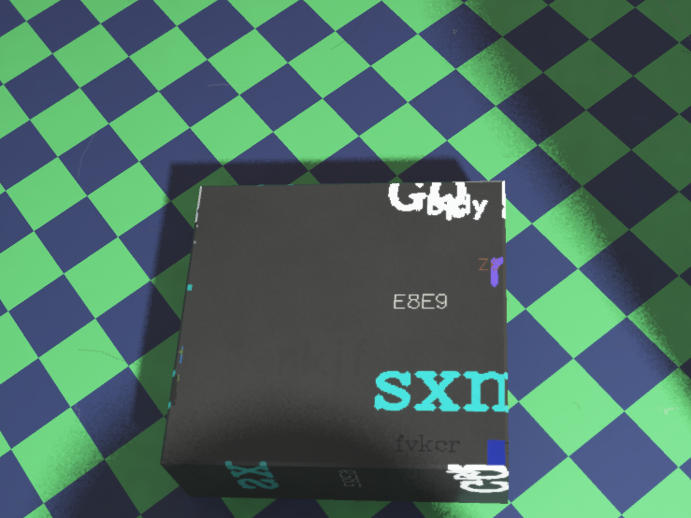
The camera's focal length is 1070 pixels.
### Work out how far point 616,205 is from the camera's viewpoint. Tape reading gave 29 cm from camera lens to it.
29 cm

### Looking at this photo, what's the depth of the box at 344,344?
around 25 cm

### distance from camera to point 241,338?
around 25.4 cm

